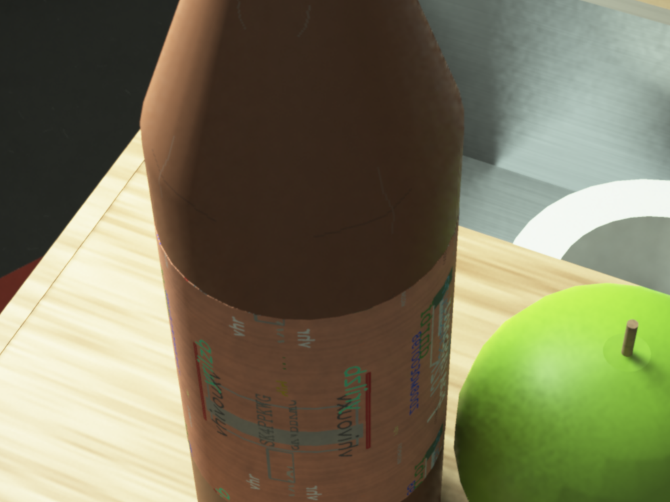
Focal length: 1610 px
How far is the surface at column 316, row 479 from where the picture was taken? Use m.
0.34
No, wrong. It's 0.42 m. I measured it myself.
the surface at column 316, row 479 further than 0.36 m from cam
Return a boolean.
True
